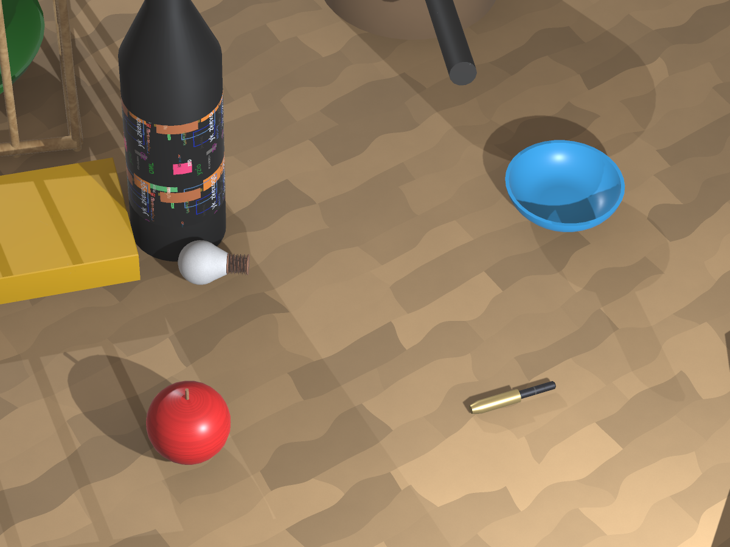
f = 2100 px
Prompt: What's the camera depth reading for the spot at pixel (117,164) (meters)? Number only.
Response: 1.72

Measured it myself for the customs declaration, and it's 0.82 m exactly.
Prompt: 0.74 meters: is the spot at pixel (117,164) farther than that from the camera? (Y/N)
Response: Y.

